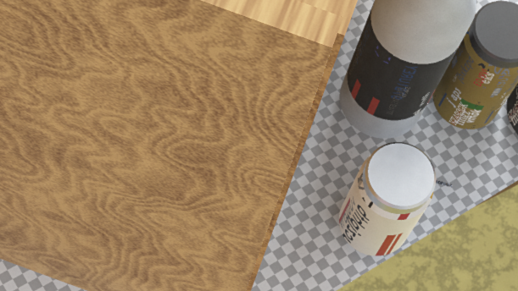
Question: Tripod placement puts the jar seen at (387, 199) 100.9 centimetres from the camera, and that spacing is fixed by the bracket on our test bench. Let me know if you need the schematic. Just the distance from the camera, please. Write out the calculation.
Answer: Distance from the camera = 100.9 cm (from the question)
No estimate is needed, so the answer is 100.9 cm.
